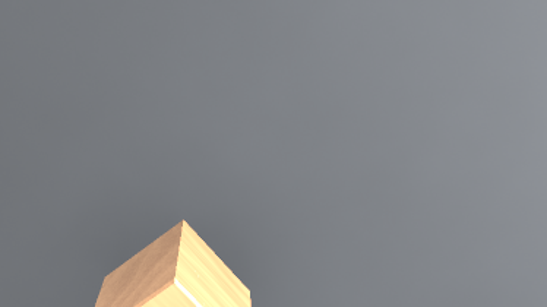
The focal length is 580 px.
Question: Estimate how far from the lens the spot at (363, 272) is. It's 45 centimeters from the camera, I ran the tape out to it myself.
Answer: 45 centimeters

